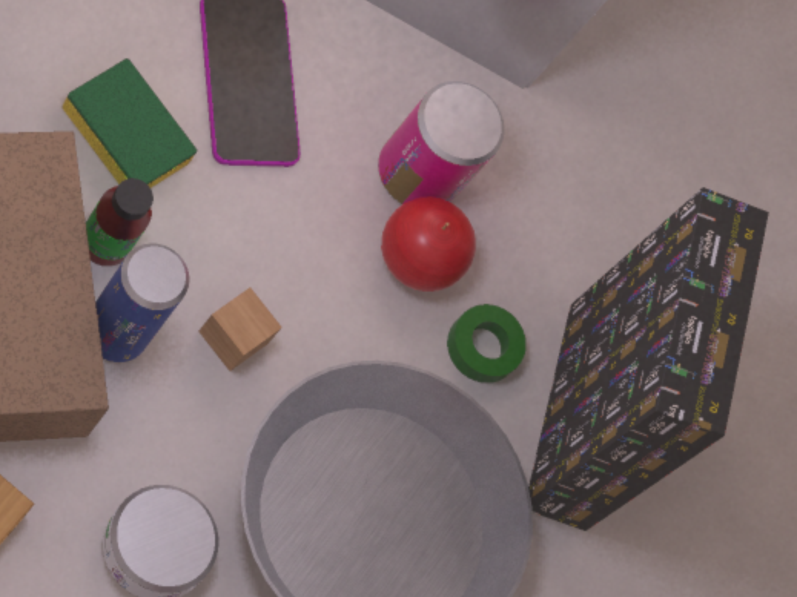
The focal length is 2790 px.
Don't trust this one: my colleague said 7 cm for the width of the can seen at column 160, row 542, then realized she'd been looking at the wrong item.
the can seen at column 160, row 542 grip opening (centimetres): 9
